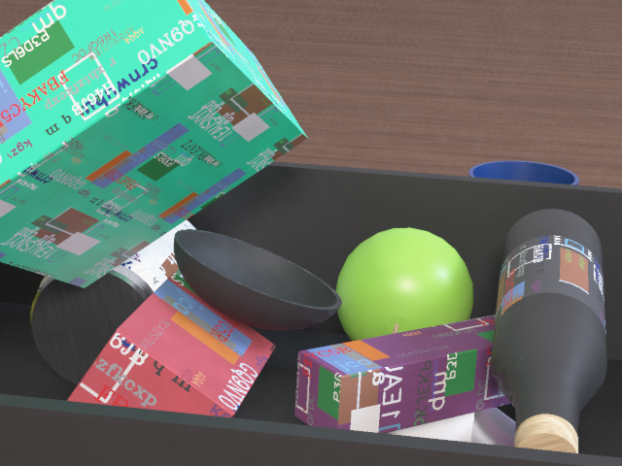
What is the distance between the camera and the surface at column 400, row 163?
Along the camera's viewing axis, the surface at column 400, row 163 is 1.419 m out.
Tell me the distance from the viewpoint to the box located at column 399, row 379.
The range from the camera to the box located at column 399, row 379 is 0.777 m.
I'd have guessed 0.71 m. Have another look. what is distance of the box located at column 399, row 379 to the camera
The box located at column 399, row 379 has a depth from the camera of 0.777 m.
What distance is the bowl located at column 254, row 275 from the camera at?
The distance from the camera to the bowl located at column 254, row 275 is 0.84 m.
